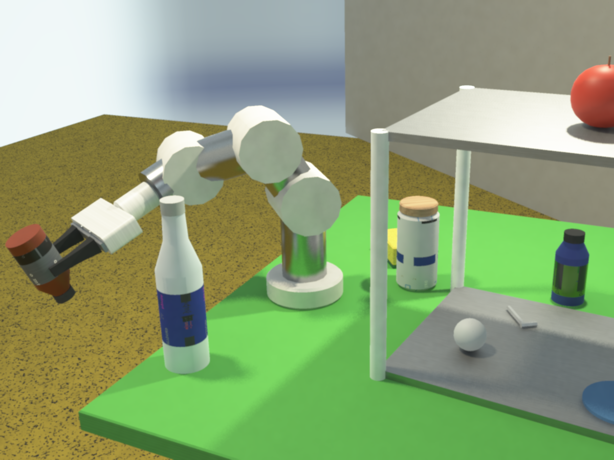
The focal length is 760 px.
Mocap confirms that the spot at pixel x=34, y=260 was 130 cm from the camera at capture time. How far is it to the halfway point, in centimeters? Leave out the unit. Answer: 65
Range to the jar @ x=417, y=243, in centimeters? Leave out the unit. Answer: 146
